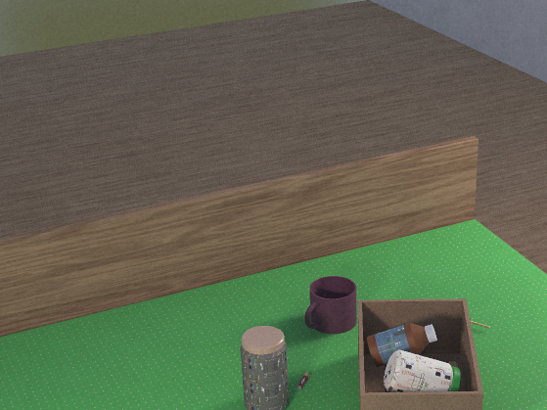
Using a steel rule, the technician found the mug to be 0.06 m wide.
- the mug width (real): 0.06 m
